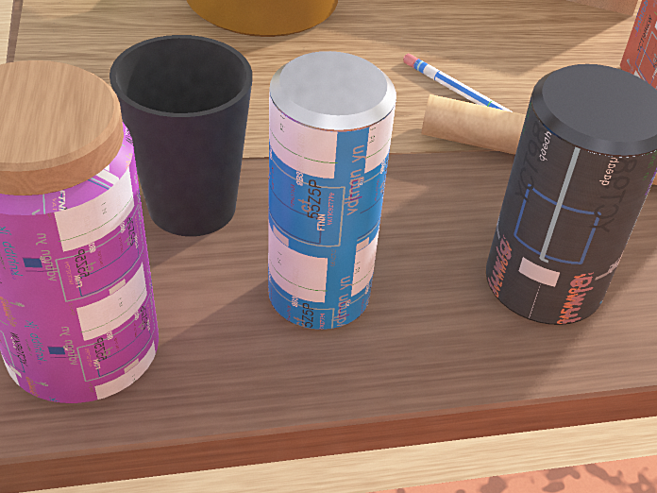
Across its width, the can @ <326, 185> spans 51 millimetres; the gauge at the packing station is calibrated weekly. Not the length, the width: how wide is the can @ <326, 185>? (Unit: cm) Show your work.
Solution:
Physical size ≈ 5.1 cm, as given
So the width is 5.1 cm.
